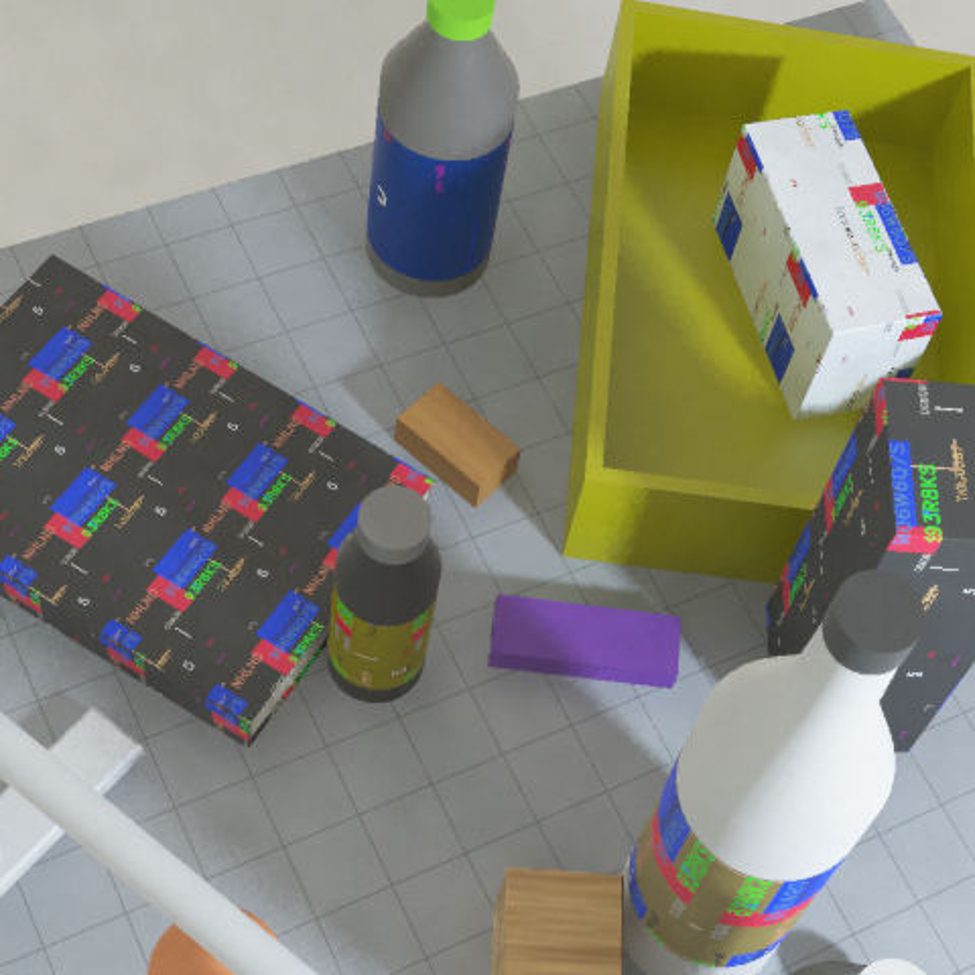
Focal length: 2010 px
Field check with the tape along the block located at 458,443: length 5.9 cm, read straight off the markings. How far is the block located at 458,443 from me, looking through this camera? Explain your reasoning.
Actual span = 5.9 cm, as given
Opposite edges: (411, 406), (503, 483)
Apparent span = sqrt((503 - 411)**2 + (483 - 406)**2) = 120 px
Depth = focal length * actual span / apparent span = 2010 * 5.9 / 120 = 98.8 cm
